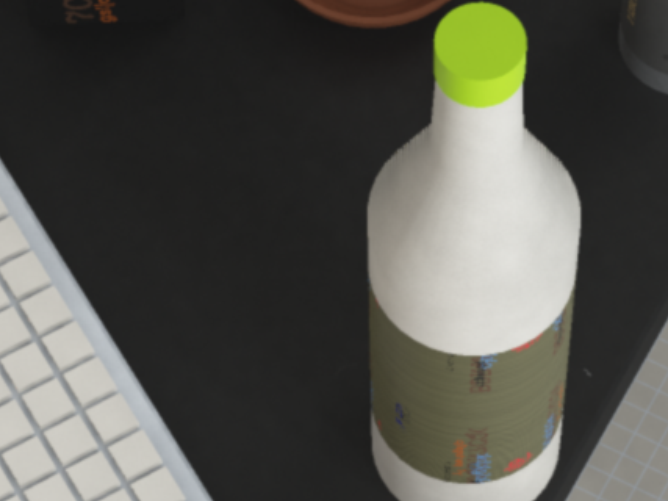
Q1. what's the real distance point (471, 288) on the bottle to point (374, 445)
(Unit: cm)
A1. 18.4 cm.

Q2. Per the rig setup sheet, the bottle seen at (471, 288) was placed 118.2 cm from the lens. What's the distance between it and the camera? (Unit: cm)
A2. 118.2 cm.

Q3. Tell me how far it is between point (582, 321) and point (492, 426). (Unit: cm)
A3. 13.4 cm.

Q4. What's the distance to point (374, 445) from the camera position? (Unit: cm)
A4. 135.1 cm.

